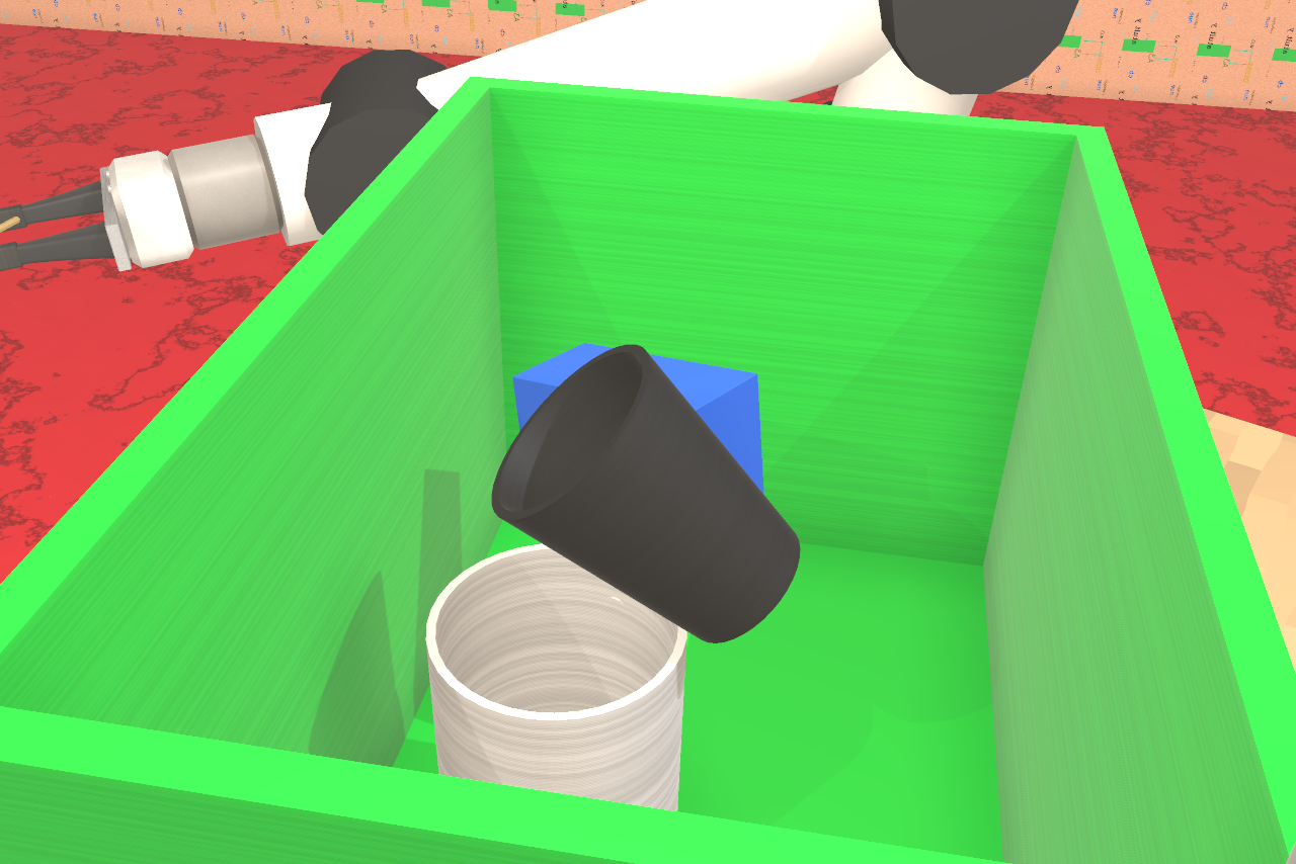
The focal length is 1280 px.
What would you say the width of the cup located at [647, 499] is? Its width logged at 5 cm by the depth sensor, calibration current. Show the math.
True size = 5.0 cm (your figure)
So the width is 5.0 cm.
